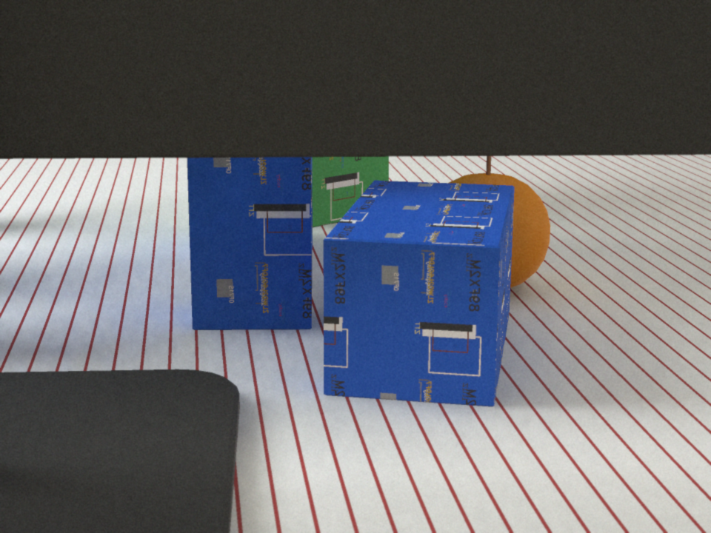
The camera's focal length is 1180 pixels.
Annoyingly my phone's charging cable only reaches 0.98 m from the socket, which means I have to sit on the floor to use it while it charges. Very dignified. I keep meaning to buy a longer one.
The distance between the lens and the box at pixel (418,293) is 0.46 m.
